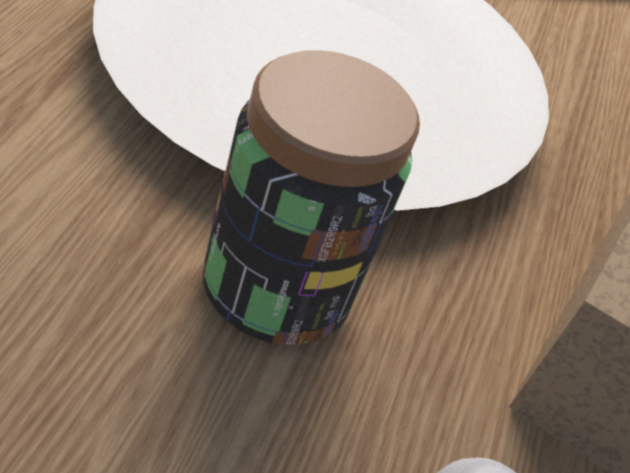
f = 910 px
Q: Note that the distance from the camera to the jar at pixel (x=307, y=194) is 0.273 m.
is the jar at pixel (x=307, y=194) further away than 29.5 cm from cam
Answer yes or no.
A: No.
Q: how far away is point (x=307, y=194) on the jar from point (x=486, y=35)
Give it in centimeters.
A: 24.8
